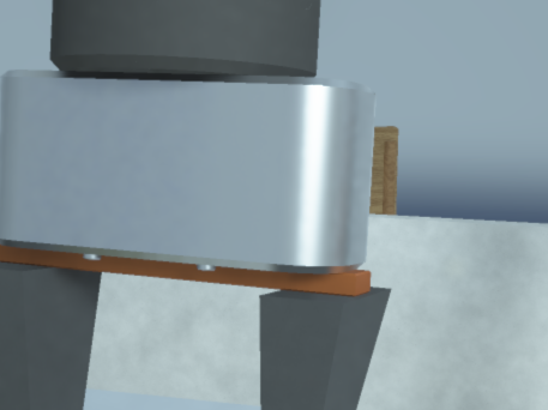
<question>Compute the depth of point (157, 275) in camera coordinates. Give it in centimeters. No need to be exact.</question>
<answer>32 cm</answer>
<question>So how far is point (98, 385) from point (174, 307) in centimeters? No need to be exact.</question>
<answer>16 cm</answer>
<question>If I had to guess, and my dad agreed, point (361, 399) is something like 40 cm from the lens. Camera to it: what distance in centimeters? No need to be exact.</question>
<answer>144 cm</answer>
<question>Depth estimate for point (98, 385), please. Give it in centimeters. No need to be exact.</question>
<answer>153 cm</answer>
